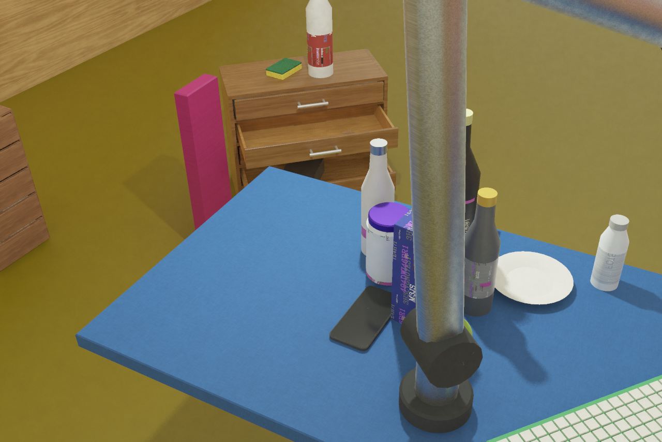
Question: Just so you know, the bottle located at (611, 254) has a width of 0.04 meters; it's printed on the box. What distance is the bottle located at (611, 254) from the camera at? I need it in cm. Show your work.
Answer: Real span = 4.0 cm (from the question)
Opposite edges: (597, 249), (625, 256)
Apparent span = sqrt((625 - 597)**2 + (256 - 249)**2) = 29 px
Focal length ~ 750 px
Distance from the camera = focal length * real span / apparent span = 750 * 4.0 / 29 = 103.4 cm
